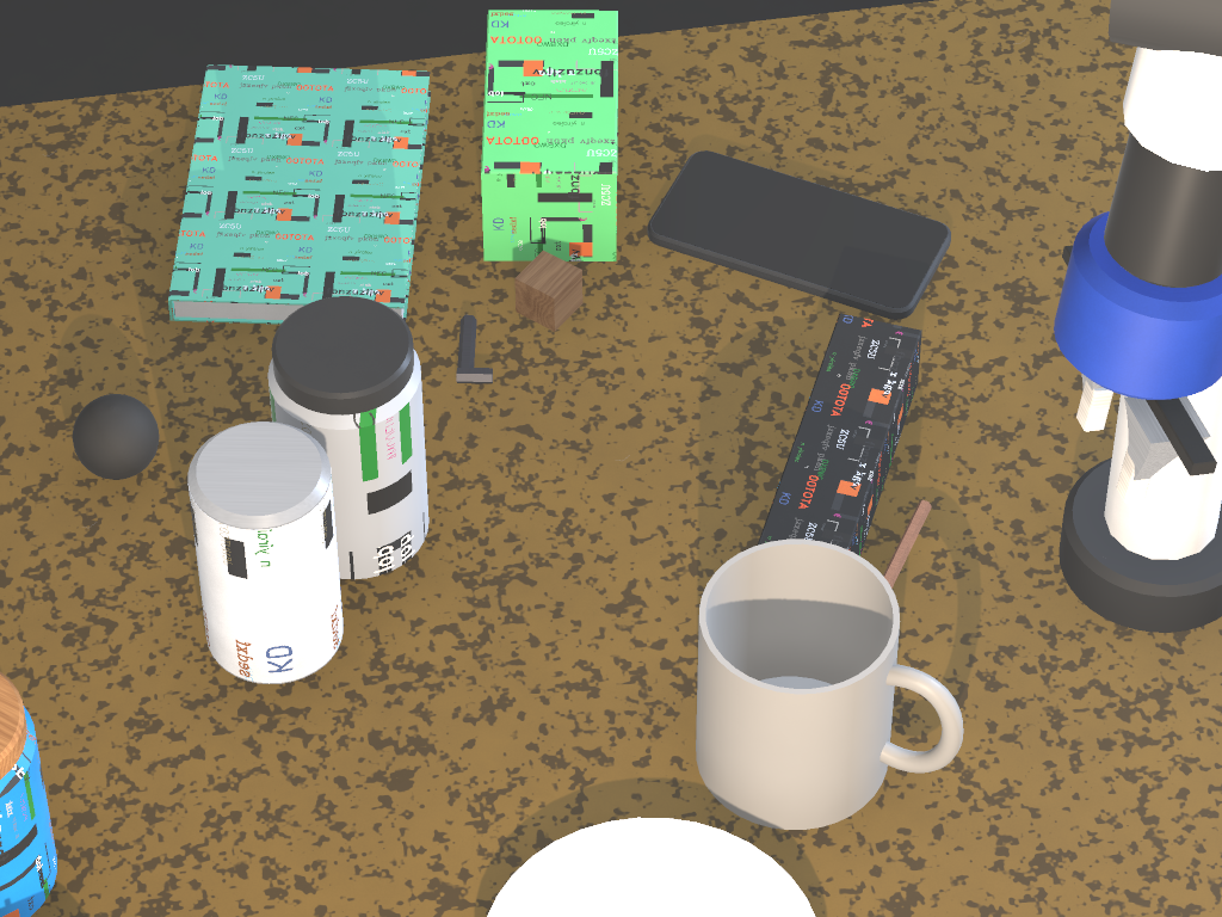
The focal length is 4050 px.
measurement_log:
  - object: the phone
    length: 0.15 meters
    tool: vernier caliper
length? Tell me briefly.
The span of the phone along its longest direction is 0.15 meters.
